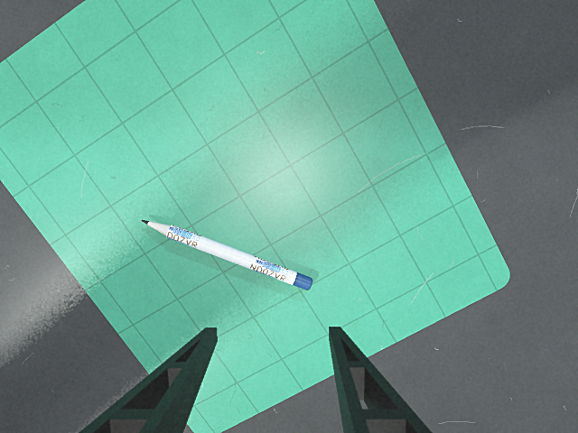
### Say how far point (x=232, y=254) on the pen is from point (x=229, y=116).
About 9.1 cm.

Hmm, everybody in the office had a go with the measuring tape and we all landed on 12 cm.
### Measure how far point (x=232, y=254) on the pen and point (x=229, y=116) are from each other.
It comes to 12 cm.

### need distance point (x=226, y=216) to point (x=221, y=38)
Straight line: 14.9 cm.

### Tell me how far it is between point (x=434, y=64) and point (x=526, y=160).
It comes to 11.6 cm.

